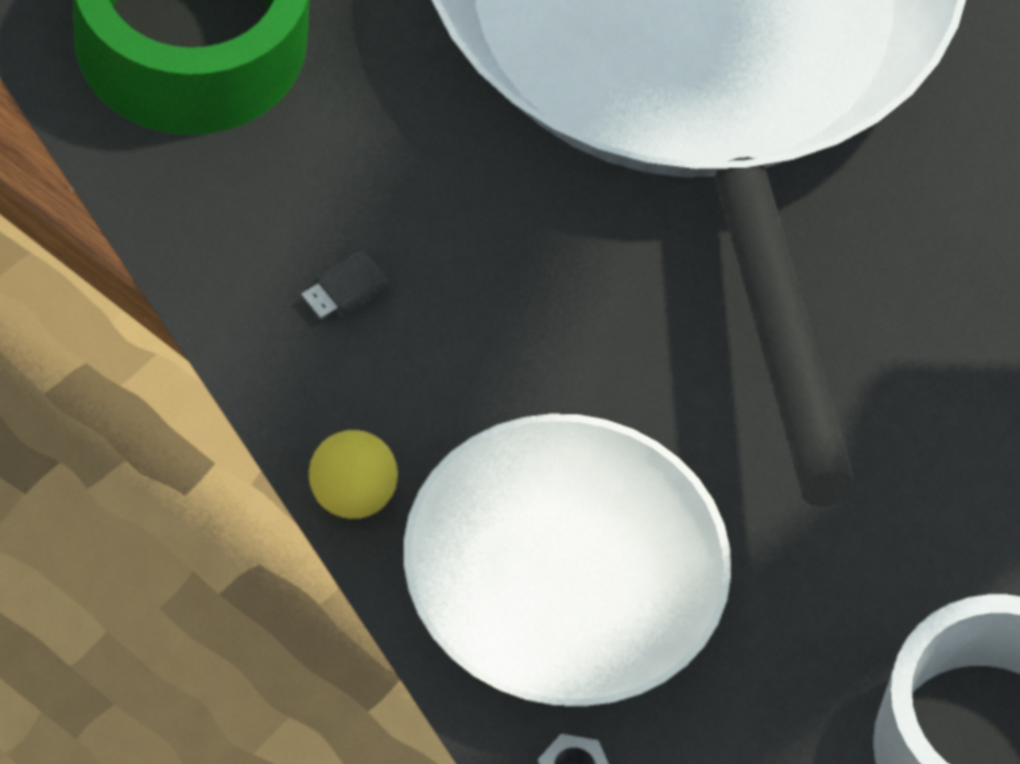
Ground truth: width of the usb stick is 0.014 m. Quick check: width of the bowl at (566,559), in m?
0.13

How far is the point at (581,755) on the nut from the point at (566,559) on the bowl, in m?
0.09

